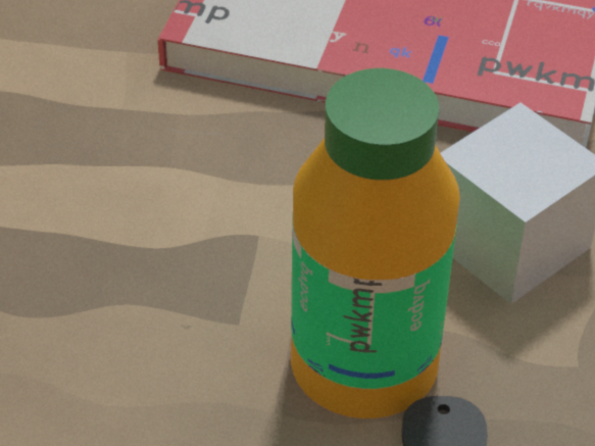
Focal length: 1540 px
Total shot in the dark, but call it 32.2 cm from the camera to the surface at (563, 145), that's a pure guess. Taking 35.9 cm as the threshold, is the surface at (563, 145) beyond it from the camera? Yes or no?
yes
